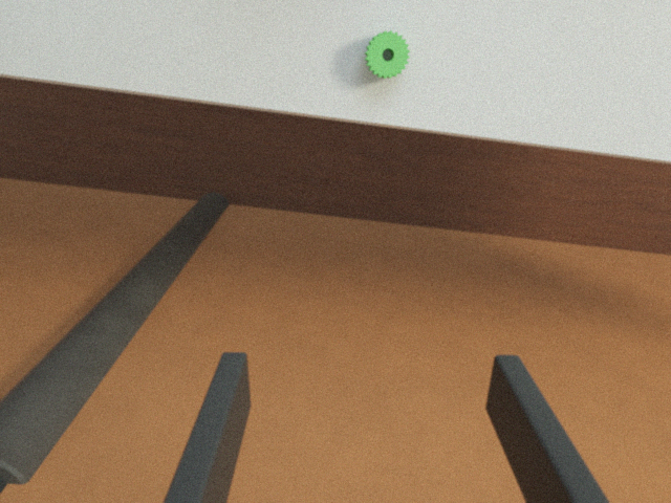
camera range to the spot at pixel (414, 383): 61.5 centimeters
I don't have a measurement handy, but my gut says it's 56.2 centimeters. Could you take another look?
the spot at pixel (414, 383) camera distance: 61.5 centimeters
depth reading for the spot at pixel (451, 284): 94.6 centimeters
